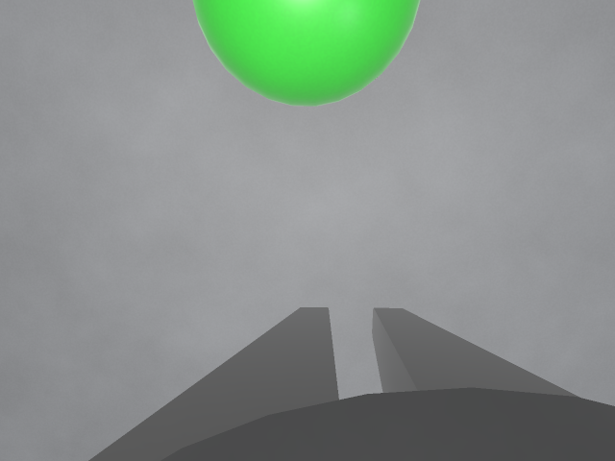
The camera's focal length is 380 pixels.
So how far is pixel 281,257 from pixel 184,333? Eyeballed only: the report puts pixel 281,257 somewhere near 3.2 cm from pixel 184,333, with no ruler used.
6 cm

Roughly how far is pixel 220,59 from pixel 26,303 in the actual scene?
15.3 cm

